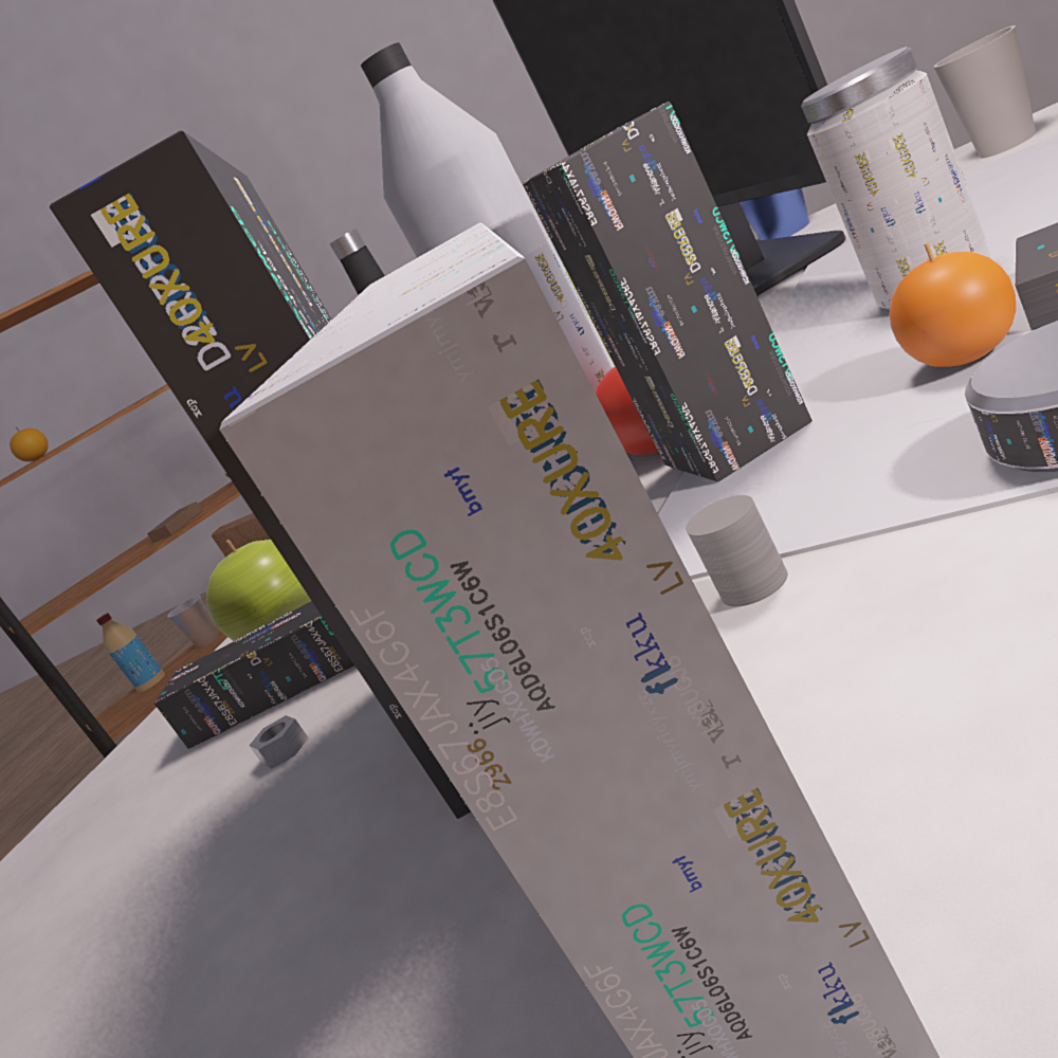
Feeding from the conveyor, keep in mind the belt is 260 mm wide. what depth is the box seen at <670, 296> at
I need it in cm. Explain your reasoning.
Real span ≈ 19.5 cm
Edge pixels: (595, 141), (753, 458)
Span in the image = √((753 − 595)² + (458 − 141)²) = 354 px
Focal length ≈ 1000 px
Depth = focal length × real span ÷ span in the image = 1000 × 19.5 ÷ 354 = 55.1 cm
